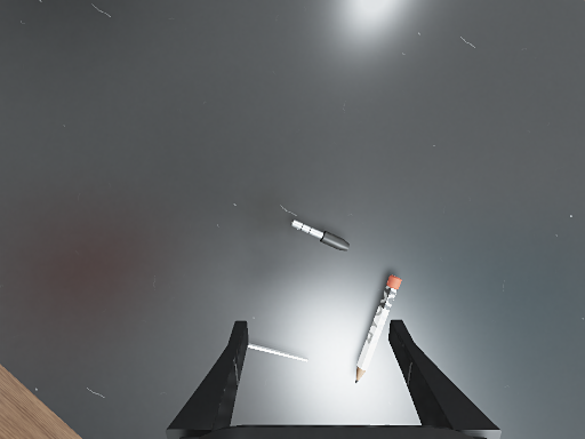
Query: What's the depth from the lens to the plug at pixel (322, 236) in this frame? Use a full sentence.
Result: The distance from the camera to the plug at pixel (322, 236) is 24.4 cm.
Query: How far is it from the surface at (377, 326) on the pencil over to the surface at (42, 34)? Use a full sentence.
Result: Measured point to point, the surface at (377, 326) on the pencil and the surface at (42, 34) are 37.2 cm apart.
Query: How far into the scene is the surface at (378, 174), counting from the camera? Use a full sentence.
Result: The camera depth at the surface at (378, 174) is 25.5 cm.
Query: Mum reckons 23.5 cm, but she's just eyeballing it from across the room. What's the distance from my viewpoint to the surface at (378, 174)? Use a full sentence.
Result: The z-distance from the camera to the surface at (378, 174) is 25.5 cm.
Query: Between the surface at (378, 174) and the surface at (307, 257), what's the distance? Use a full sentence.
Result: The surface at (378, 174) and the surface at (307, 257) are 9.9 cm apart.
